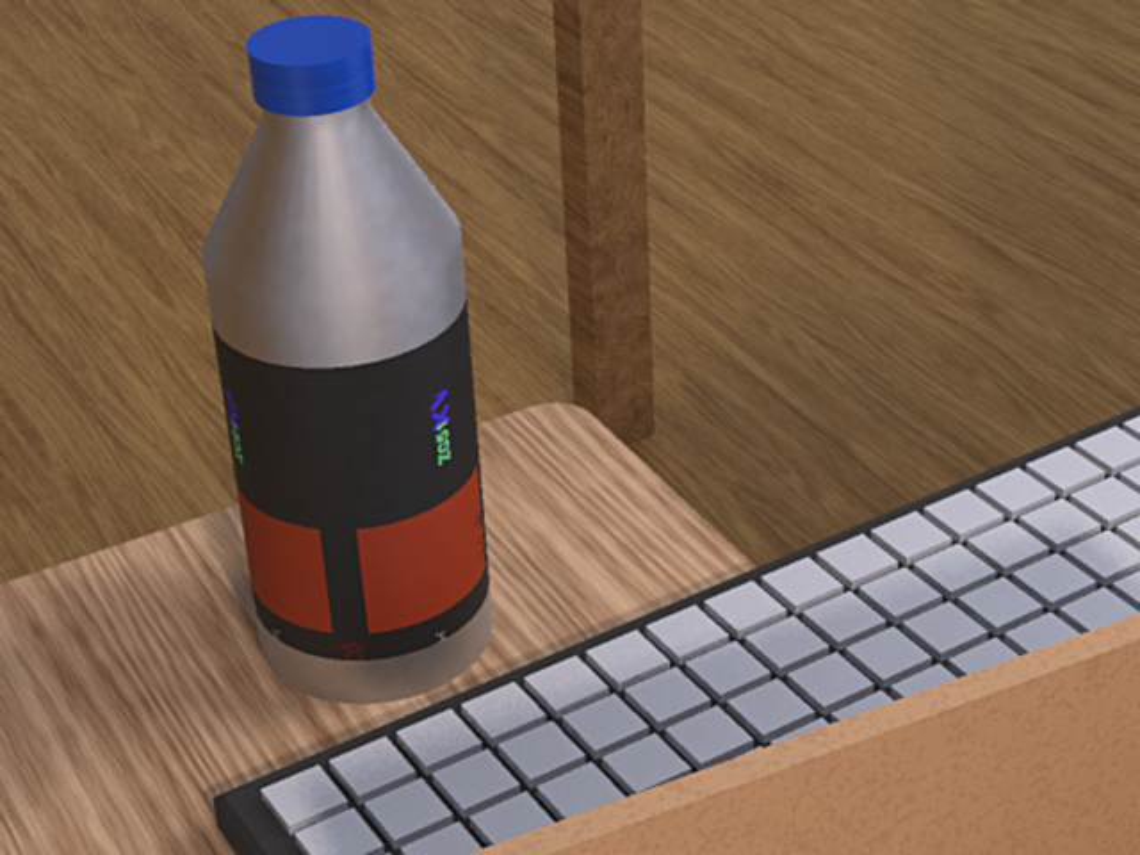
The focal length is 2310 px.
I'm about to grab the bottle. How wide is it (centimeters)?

6.4 centimetres

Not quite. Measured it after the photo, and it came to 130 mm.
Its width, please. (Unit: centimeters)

13 centimetres

